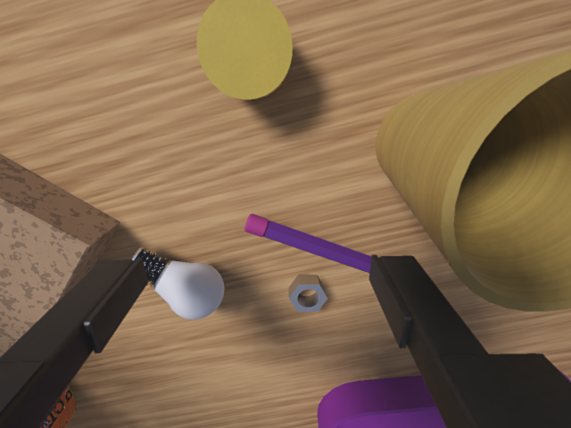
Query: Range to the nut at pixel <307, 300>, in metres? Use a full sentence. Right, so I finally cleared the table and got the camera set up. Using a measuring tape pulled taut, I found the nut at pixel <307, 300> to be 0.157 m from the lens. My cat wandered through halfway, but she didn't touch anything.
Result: Relative to the camera, the nut at pixel <307, 300> sits at a depth of 0.157 m.
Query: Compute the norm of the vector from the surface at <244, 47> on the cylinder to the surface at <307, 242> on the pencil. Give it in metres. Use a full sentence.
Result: The Euclidean distance from the surface at <244, 47> on the cylinder to the surface at <307, 242> on the pencil measures 0.083 m.
